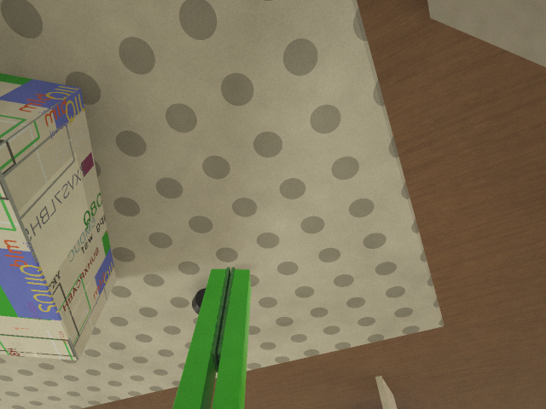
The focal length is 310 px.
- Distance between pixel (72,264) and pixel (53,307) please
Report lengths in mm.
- Around 21 mm, point to point.
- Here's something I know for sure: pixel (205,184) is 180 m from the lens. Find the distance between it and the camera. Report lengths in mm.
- Roughly 181 mm. The 180 m figure must have the wrong number or unit.
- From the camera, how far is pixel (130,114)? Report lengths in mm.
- The depth is 154 mm.
